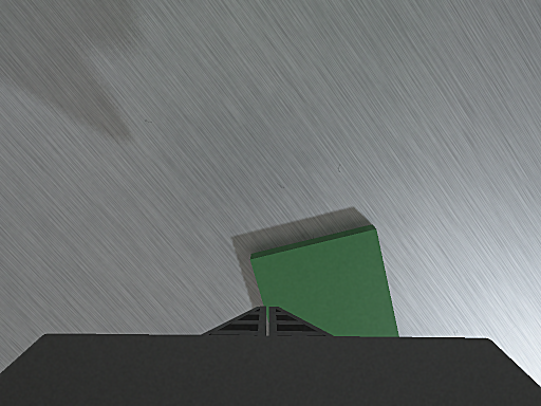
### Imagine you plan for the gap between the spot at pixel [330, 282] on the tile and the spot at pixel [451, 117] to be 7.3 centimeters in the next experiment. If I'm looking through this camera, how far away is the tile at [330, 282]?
Around 20.7 centimeters

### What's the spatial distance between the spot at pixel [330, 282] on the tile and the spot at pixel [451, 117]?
Around 10.9 centimeters

